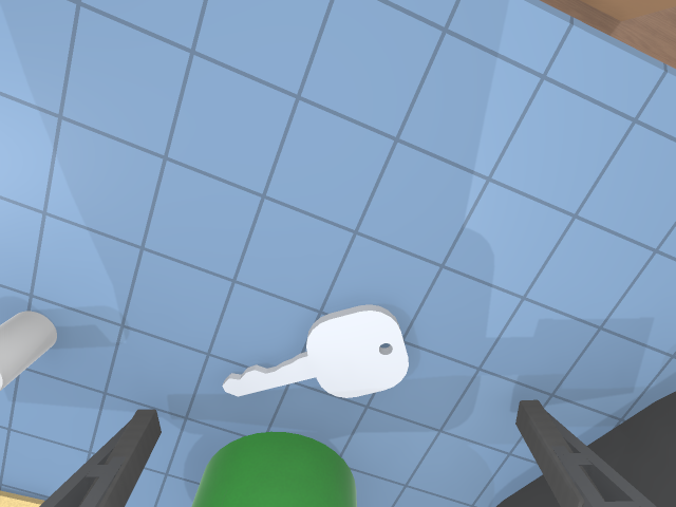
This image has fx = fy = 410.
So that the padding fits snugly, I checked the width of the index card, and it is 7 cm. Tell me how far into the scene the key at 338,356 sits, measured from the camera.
It's 12 cm away.
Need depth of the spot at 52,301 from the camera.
Looks like 11.7 cm.
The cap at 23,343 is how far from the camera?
Close to 10.9 cm.
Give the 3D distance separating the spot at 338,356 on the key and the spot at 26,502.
Close to 12.2 cm.
